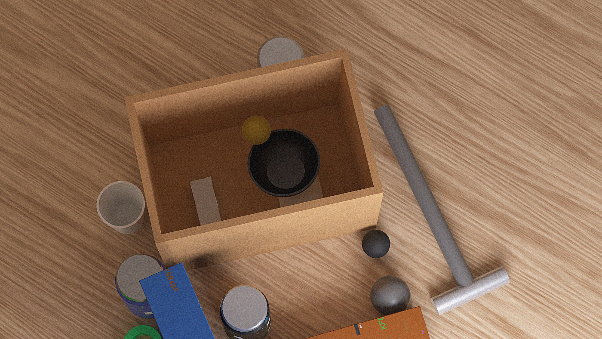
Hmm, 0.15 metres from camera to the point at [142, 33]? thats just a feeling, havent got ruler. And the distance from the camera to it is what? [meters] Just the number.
2.38
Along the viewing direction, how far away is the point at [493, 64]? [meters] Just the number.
2.37
